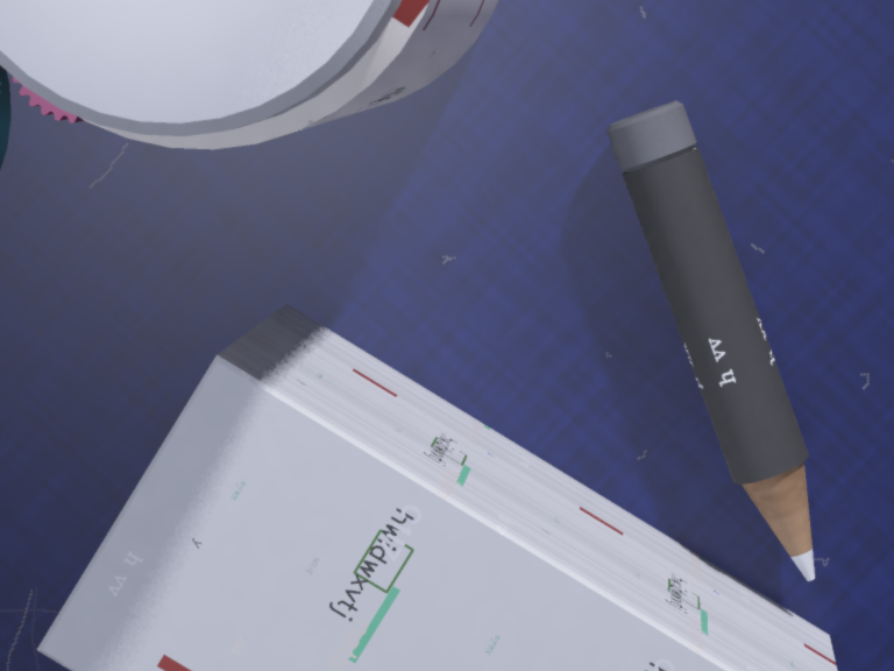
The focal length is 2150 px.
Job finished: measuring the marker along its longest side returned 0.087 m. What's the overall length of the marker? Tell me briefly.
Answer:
I'll go with the given 0.087 m.
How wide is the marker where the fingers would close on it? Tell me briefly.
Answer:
0.014 m
